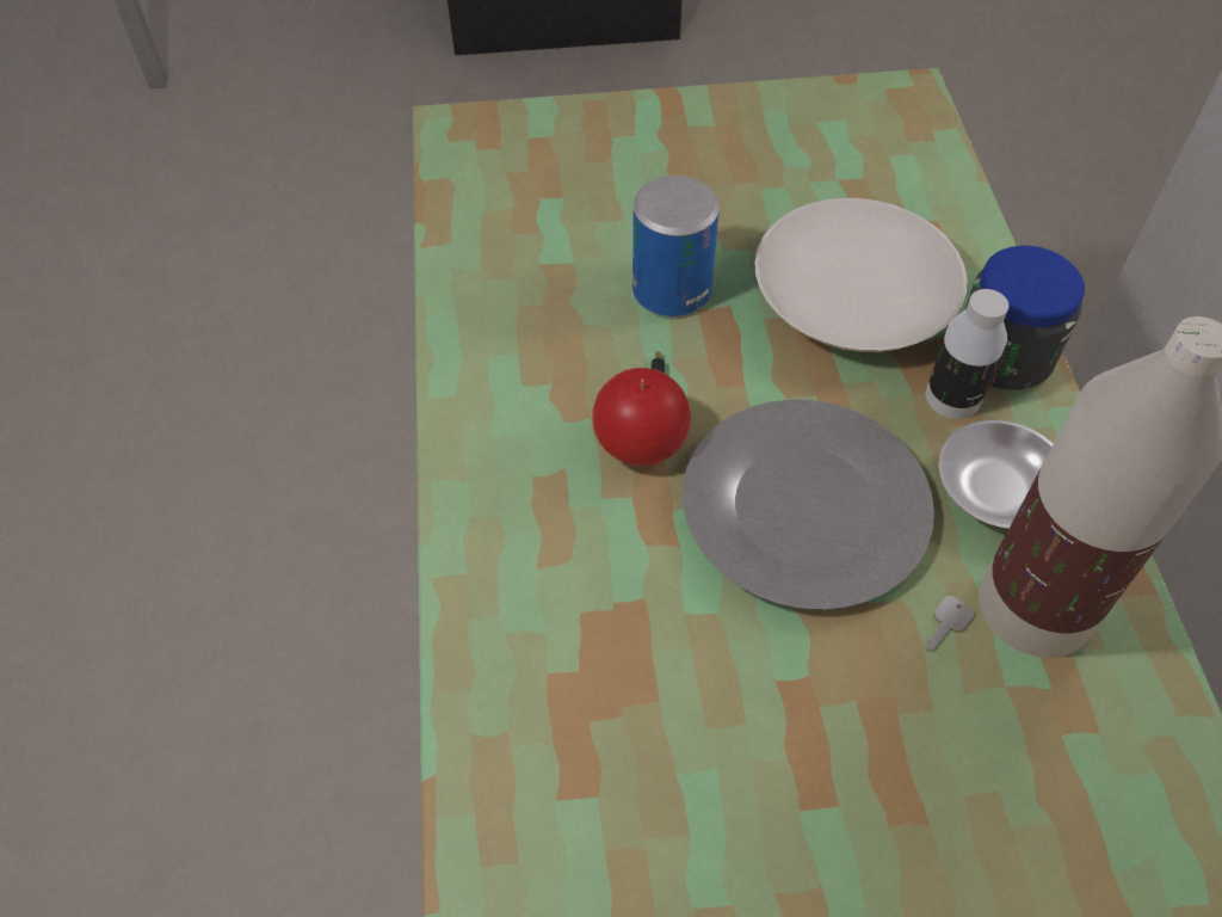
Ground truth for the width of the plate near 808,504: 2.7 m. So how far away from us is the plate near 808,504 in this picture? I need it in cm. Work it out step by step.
2.7 m can't be right, so I'll go by the picture.
Physical span ≈ 20.0 cm
Endpoints: (683, 504), (932, 504)
Apparent span = 932 − 683 = 249 px
Focal length ≈ 1150 px
Distance from the camera = focal length × physical span / apparent span = 1150 × 20.0 / 249 = 92.4 cm
